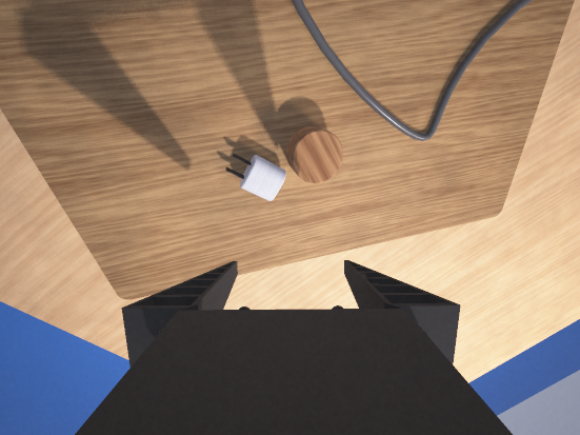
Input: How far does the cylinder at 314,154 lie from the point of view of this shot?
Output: around 185 mm
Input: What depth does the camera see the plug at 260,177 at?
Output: around 188 mm
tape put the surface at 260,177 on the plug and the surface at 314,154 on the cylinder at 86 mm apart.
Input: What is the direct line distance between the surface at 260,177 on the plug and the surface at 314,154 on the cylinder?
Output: 86 mm
